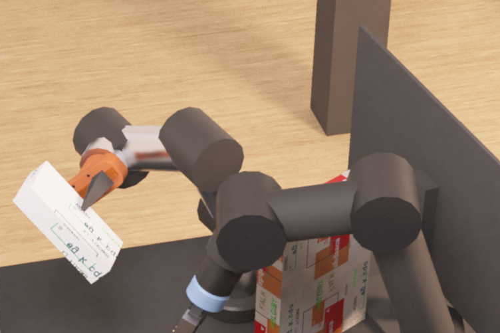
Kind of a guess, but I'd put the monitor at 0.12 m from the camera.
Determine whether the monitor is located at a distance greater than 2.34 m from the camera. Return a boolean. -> true
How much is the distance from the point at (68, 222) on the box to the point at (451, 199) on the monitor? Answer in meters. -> That's roughly 0.61 m.
